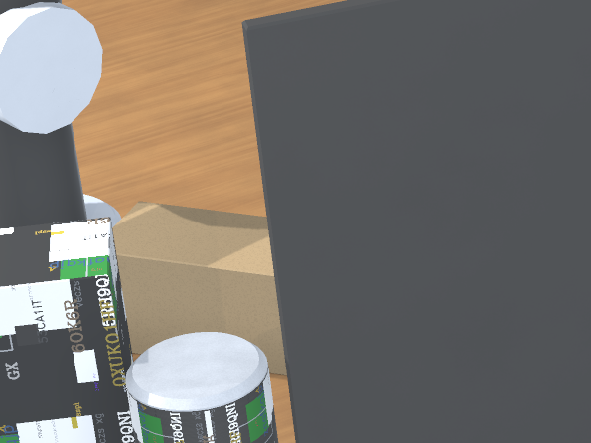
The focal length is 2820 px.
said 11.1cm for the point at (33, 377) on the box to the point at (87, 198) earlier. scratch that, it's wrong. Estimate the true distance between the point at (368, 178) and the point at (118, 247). Approximately 61cm.
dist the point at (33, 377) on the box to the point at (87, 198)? 32.8cm or so.
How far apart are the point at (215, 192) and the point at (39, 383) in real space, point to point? The distance is about 39.9cm.
